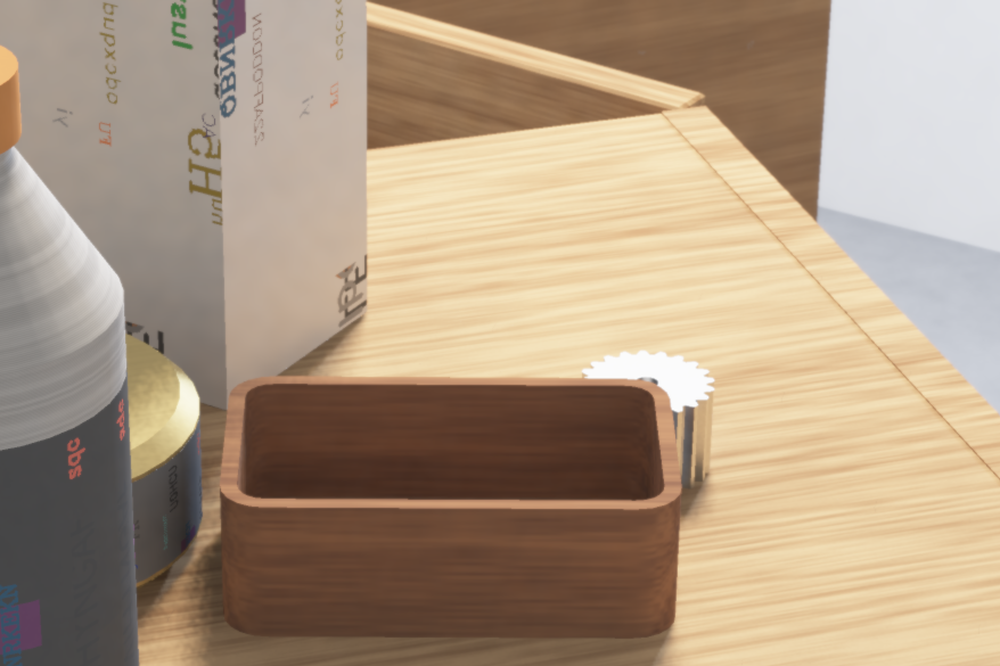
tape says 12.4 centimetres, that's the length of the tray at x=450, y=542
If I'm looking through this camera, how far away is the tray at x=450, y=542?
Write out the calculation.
Actual size: about 12.4 cm, as given
Opposite edges: (220, 506), (680, 508)
Size in the image = sqrt((680 - 220)^2 + (508 - 506)^2) = 460 px
Focal length: about 3540 px
Depth = focal length * actual size / size in the image = 3540 * 12.4 / 460 = 95.4 cm
